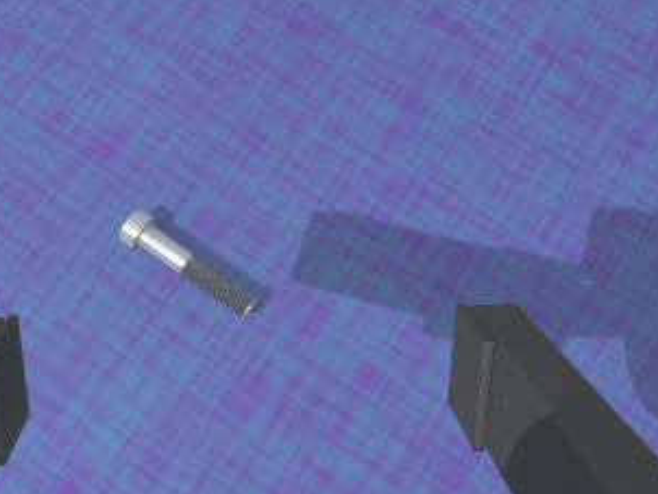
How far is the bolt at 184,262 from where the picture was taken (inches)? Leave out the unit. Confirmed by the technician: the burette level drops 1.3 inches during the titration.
8.5
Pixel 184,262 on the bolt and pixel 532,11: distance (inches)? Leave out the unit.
6
